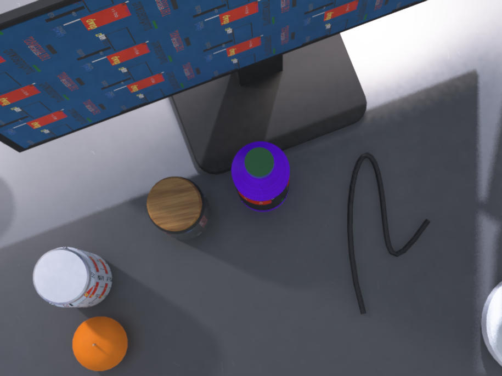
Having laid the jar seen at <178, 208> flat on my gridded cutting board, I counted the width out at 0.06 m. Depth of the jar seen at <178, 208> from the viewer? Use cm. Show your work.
Real size = 6.0 cm (your figure)
Edges: (163, 231), (195, 183)
Apparent size = sqrt((195 - 163)^2 + (231 - 183)^2) = 58 px
Focal length ≈ 920 px
Distance = focal length * real size / apparent size = 920 * 6.0 / 58 = 95.2 cm
